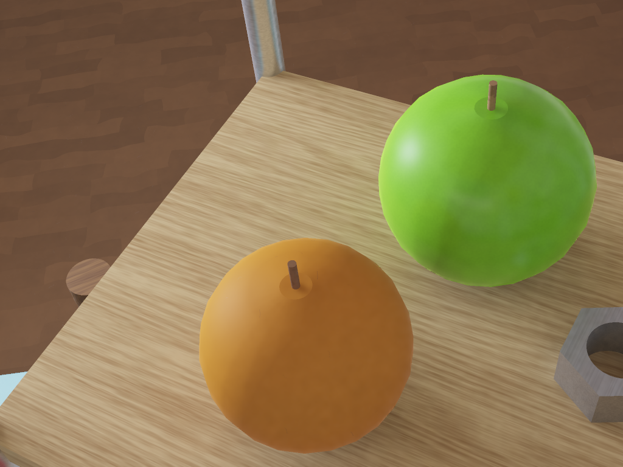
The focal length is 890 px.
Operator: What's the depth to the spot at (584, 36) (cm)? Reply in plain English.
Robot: I'd estimate 257.2 cm.
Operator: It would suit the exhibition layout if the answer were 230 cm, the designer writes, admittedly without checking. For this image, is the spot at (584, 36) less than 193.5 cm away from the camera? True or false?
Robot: false
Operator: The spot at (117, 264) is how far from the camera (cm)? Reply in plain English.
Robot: The spot at (117, 264) sits about 33.8 cm away.
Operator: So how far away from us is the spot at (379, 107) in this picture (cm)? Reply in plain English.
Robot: About 38 cm from the camera.
